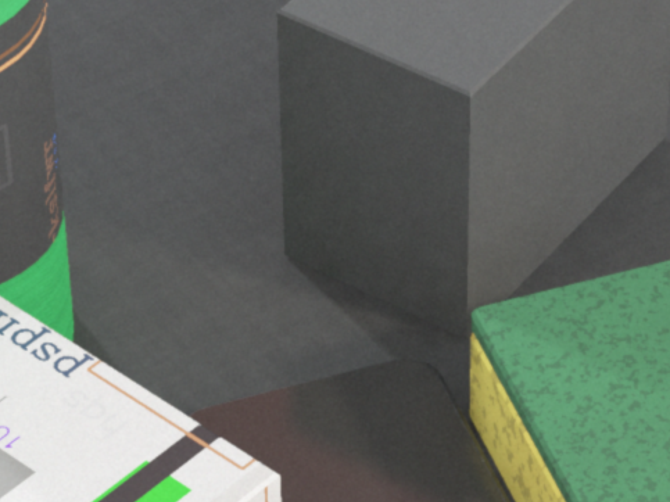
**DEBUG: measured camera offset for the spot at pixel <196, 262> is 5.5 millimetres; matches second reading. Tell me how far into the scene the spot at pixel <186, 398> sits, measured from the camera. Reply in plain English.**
Its depth is about 892 millimetres.

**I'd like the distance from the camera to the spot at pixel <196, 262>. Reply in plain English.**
That 5.5 millimetres doesn't fit this picture. I'd estimate 930 millimetres.

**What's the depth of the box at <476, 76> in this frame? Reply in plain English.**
About 857 millimetres.

